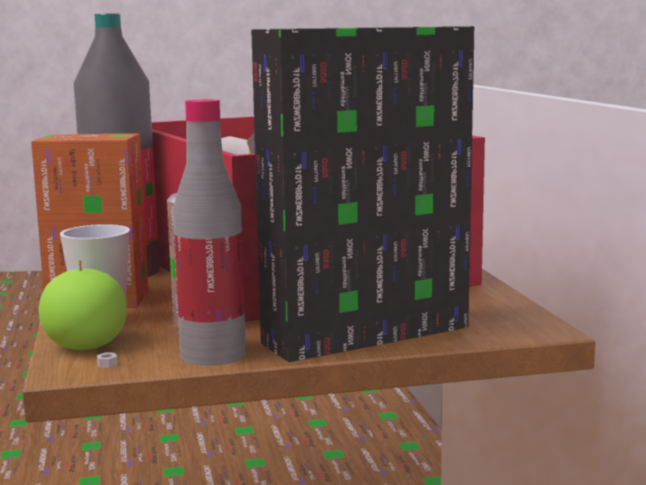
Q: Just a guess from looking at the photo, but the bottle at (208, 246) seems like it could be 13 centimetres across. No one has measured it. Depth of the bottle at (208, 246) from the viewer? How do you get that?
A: Actual size ~ 5.9 cm
Edges: (173, 233), (241, 231)
Apparent size = sqrt((241 - 173)**2 + (233 - 231)**2) = 68 px
Focal length ~ 940 px
Depth = focal length * actual size / apparent size = 940 * 5.9 / 68 = 81.6 cm
